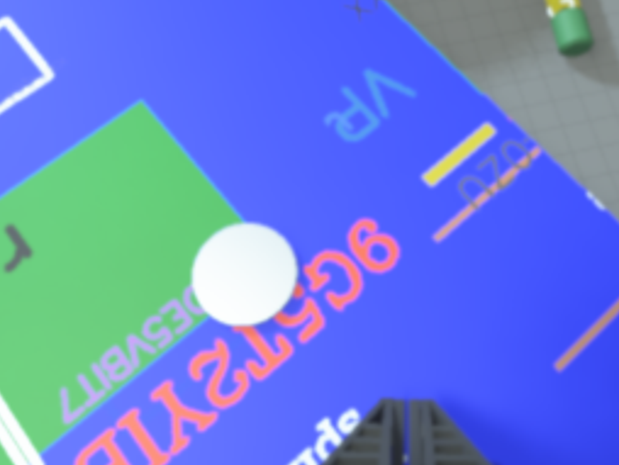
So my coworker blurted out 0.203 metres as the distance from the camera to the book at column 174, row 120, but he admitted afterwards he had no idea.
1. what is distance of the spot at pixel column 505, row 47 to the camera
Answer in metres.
0.205 metres
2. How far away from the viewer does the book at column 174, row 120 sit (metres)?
0.177 metres
